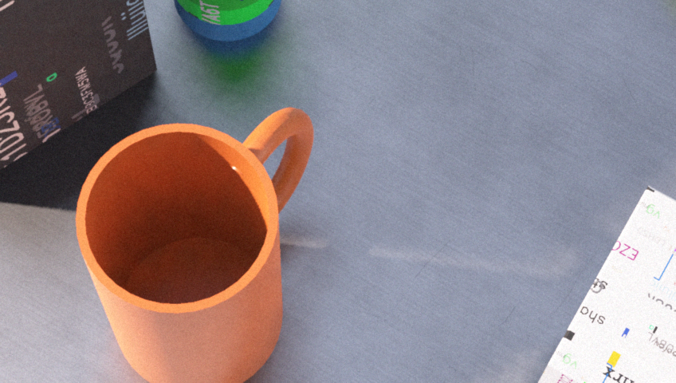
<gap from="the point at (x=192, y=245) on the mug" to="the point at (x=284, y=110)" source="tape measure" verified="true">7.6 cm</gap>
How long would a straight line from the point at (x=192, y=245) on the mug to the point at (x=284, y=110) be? 7.6 cm.
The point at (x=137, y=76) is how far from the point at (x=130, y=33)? ~3 cm.
